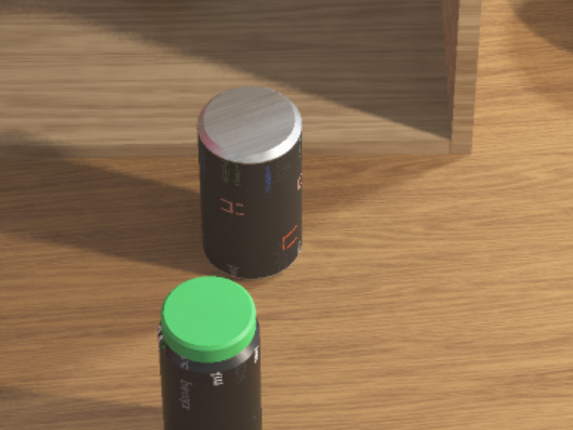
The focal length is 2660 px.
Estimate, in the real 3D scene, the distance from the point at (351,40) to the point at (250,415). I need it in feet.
1.2 ft.
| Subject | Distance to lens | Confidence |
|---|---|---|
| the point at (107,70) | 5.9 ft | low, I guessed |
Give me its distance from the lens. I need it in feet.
6.1 ft.
